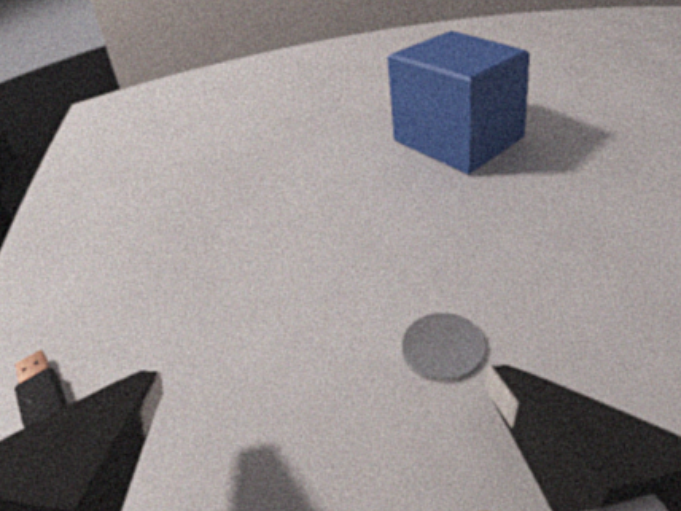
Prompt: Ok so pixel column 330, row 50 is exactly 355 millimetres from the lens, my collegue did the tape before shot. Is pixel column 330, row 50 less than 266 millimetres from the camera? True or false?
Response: false

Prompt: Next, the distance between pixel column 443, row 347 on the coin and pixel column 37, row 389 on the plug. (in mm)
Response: 130 millimetres

